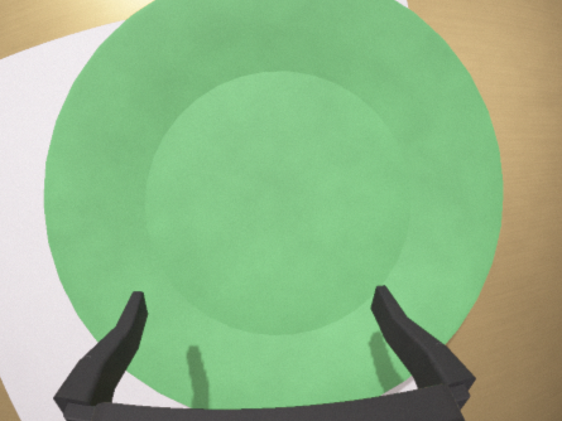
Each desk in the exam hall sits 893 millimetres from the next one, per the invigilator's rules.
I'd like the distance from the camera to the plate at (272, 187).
173 millimetres
